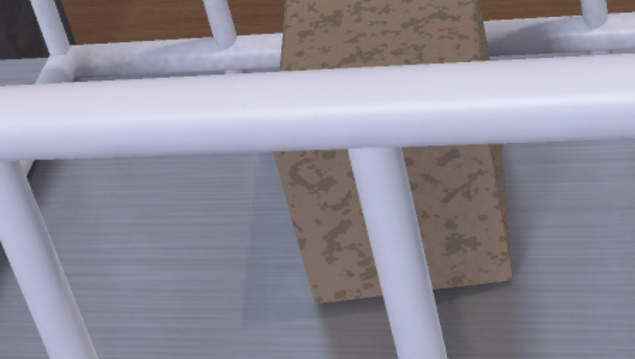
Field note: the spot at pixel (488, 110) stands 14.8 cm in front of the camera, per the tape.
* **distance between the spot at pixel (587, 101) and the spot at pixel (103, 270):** 19.3 cm.
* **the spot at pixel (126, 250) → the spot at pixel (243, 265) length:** 2.6 cm.
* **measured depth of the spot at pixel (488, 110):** 14.8 cm.
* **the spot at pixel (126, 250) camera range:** 32.9 cm.
